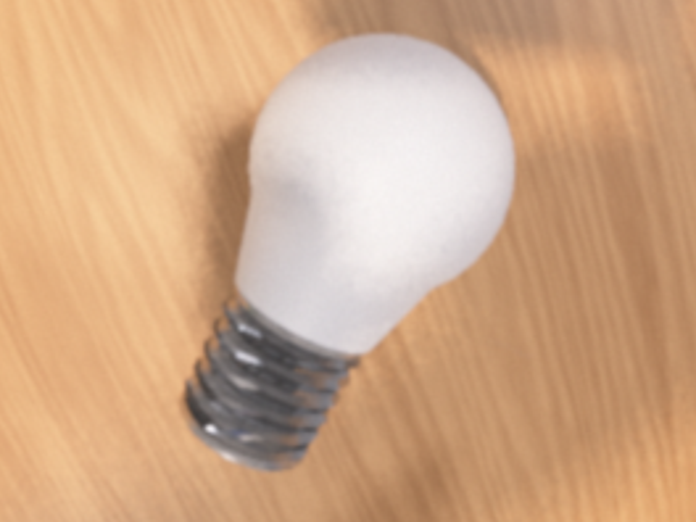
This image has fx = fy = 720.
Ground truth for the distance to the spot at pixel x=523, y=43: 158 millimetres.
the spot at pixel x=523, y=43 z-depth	158 millimetres
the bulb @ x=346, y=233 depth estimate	118 millimetres
